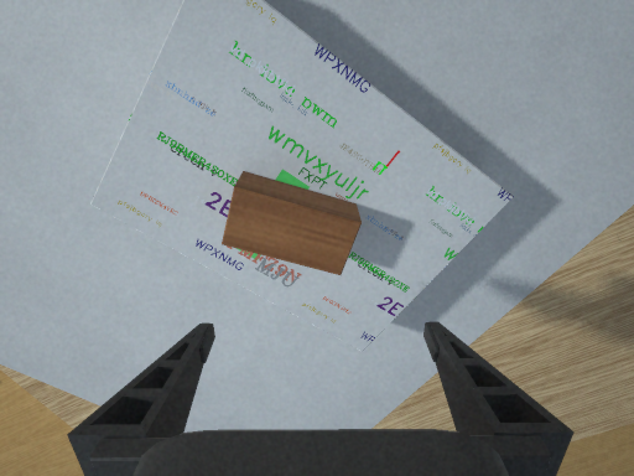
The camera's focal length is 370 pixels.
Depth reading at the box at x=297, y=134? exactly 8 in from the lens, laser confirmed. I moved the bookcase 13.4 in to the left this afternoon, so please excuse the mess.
8 in
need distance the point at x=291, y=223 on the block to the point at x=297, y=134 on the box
1.9 in
